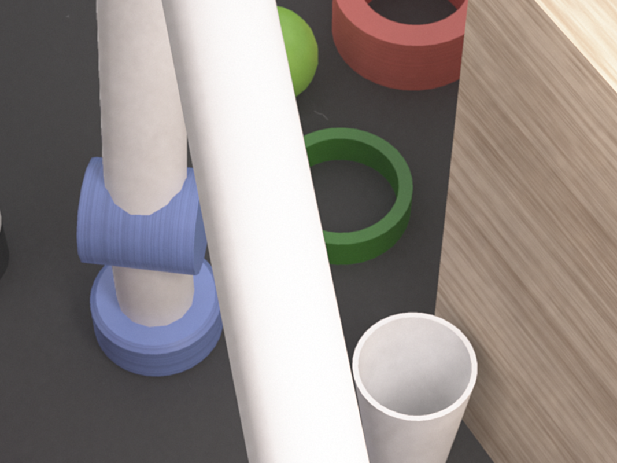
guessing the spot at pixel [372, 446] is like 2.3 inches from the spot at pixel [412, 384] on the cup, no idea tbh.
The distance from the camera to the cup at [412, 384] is 44.8 inches.
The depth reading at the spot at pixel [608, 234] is 34.3 inches.
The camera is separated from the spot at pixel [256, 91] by 30.7 inches.
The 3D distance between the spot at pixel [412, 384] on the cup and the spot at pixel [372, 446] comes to 1.9 inches.
